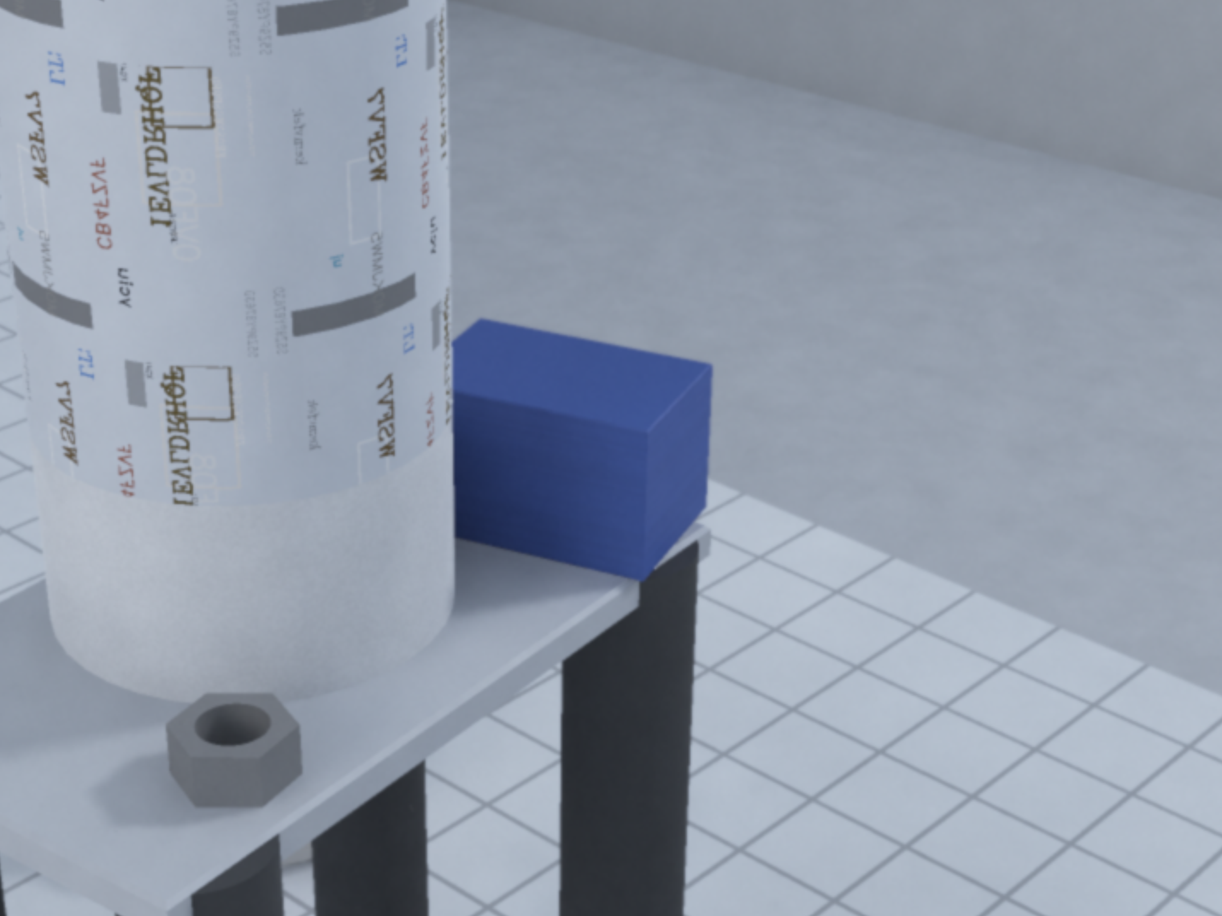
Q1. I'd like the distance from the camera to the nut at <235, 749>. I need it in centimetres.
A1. 38 centimetres.

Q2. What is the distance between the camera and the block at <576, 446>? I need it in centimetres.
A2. 44 centimetres.

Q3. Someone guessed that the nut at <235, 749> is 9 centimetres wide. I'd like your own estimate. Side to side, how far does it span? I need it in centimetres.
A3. 2 centimetres.

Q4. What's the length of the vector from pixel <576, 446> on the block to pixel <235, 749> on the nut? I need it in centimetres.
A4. 10 centimetres.

